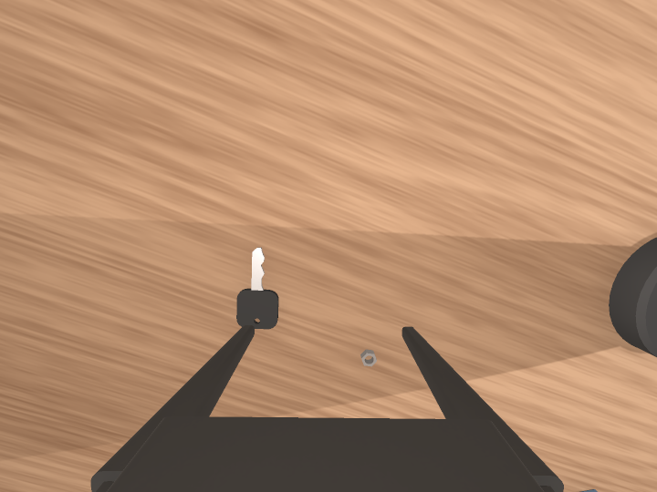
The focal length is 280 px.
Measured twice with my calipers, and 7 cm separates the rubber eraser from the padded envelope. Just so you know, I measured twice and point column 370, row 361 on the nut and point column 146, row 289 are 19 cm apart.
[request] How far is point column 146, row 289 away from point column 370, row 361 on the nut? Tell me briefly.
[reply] 19 cm, going by the figure you gave.
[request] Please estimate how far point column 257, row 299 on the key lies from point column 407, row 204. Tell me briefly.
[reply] I get 14 cm.
